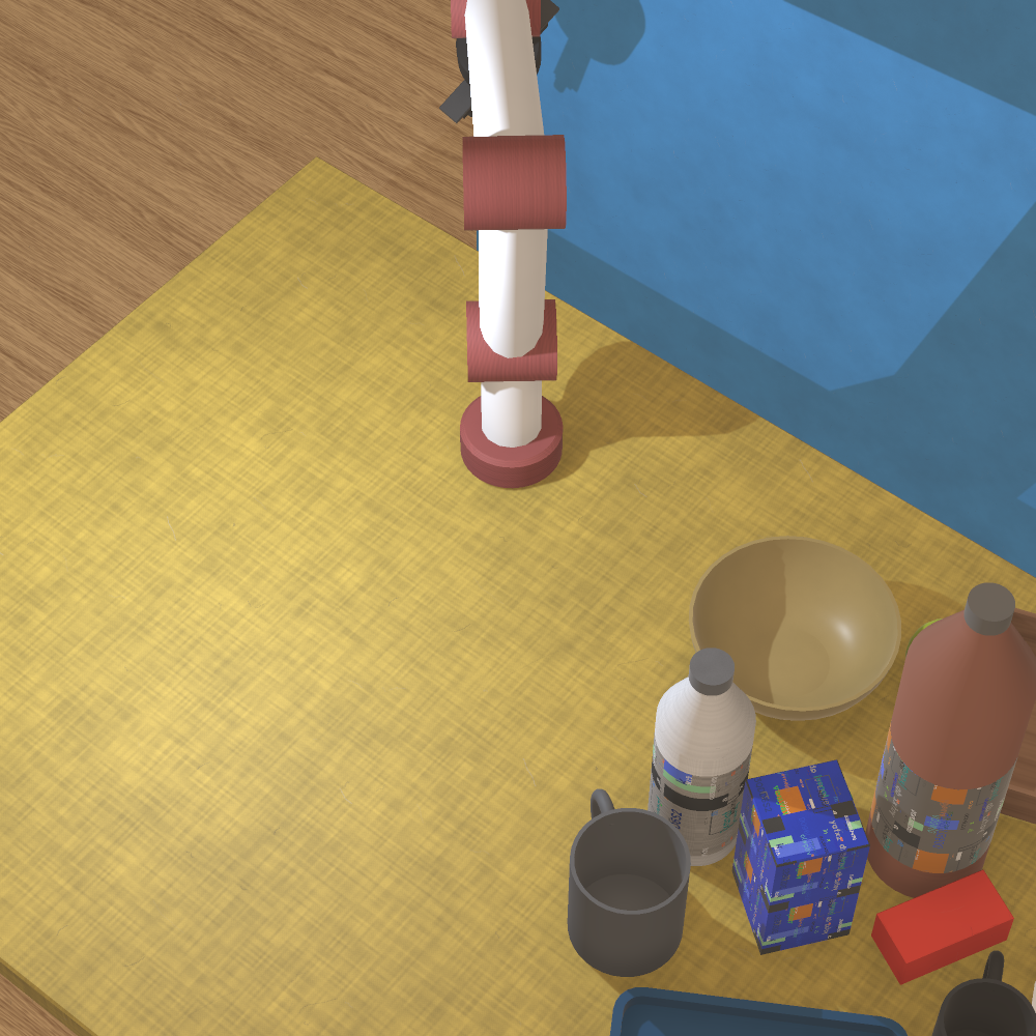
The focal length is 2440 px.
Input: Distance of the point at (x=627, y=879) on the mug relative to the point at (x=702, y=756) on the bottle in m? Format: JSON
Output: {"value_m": 0.15}
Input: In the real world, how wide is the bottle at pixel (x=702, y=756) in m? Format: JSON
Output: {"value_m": 0.07}
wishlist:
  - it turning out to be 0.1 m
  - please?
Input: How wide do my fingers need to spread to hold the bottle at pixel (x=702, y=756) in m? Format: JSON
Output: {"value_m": 0.07}
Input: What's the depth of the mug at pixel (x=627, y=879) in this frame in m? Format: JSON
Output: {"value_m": 1.76}
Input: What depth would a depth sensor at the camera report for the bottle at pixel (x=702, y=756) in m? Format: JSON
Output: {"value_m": 1.65}
